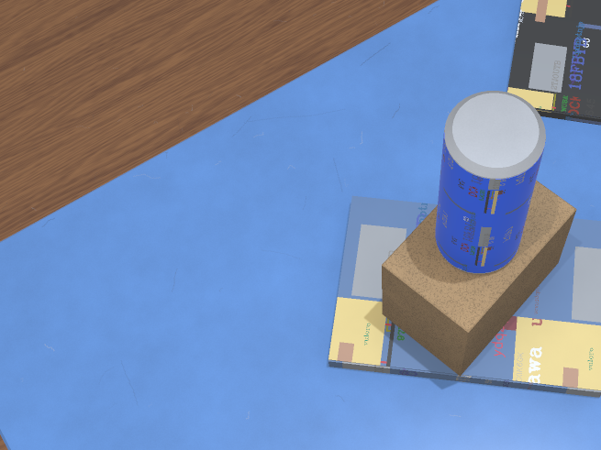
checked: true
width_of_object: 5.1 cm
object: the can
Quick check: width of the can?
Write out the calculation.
Real size ≈ 5.1 cm (as stated)
So the width is 5.1 cm.
